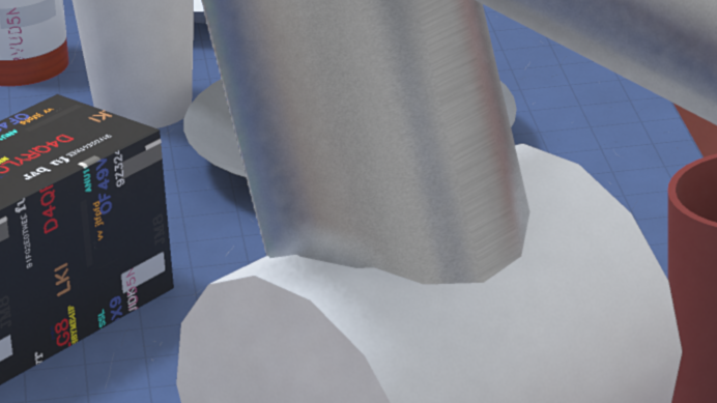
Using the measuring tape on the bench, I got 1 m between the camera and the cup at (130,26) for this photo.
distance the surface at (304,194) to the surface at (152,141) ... 0.33 m.
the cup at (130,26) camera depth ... 1 m.
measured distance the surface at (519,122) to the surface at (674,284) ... 0.23 m.
